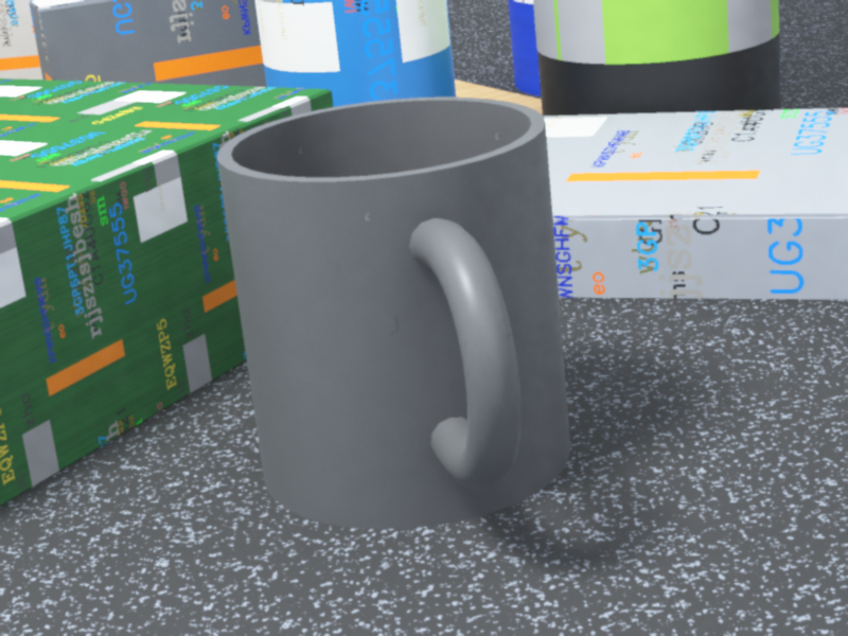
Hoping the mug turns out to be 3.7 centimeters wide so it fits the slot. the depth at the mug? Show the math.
Real size ≈ 6.8 cm
Opposite edges: (243, 329), (558, 298)
Size in pixels = √((558 − 243)² + (329 − 298)²) = 317 px
Focal length ≈ 1660 px
Depth = focal length × real size / size in pixels = 1660 × 6.8 / 317 = 35.6 cm
